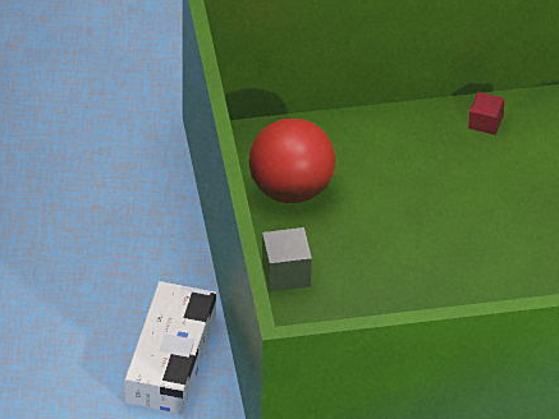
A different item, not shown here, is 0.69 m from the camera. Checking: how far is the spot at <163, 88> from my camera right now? 4.09 m
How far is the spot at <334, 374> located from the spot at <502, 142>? 0.4 m
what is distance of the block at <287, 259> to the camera 3.91 m
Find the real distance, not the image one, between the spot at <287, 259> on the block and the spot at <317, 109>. 0.2 m
